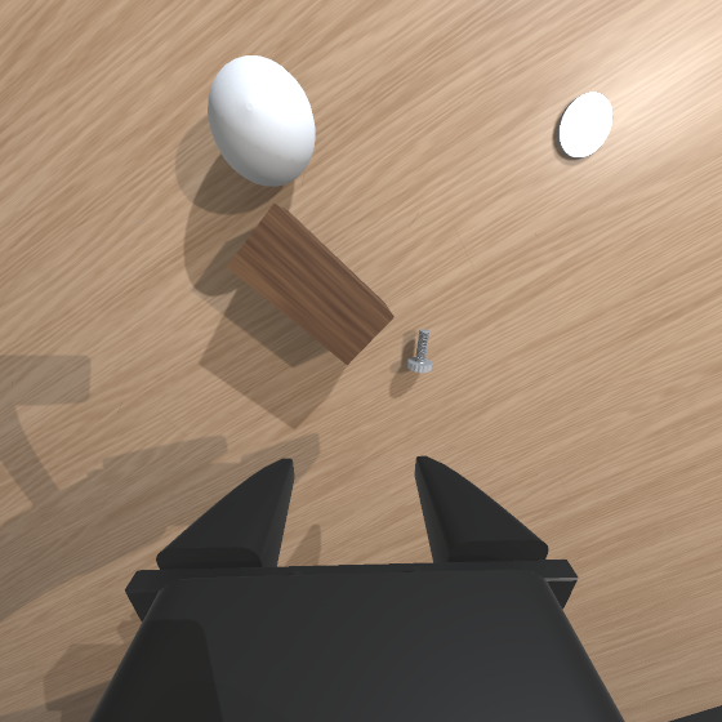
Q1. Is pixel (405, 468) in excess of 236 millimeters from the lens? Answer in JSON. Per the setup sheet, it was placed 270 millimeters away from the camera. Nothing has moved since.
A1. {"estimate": true}

